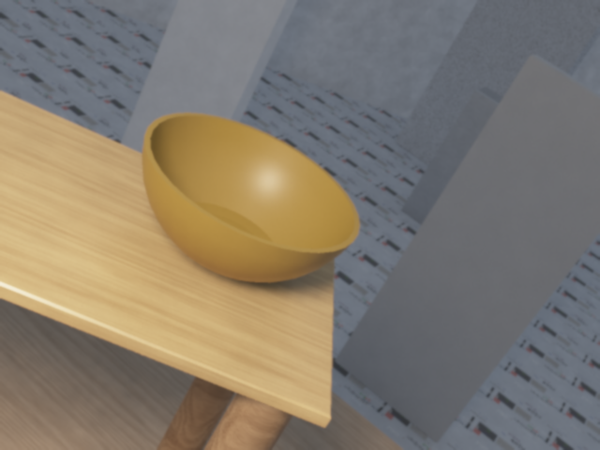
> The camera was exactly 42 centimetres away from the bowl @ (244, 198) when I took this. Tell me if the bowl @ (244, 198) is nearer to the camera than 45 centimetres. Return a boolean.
True
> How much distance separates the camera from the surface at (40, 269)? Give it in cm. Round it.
About 32 centimetres.
